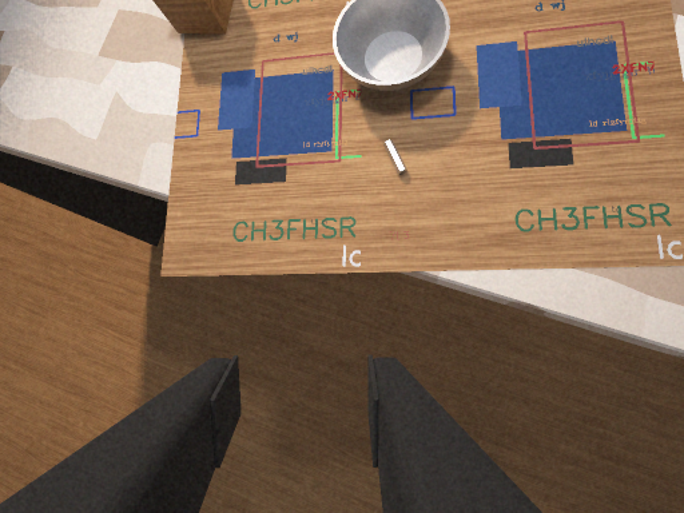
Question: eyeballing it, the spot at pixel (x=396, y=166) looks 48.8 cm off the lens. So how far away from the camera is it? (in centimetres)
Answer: roughly 37.8 cm

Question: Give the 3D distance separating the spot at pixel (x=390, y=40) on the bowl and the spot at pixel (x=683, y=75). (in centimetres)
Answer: roughly 23 cm

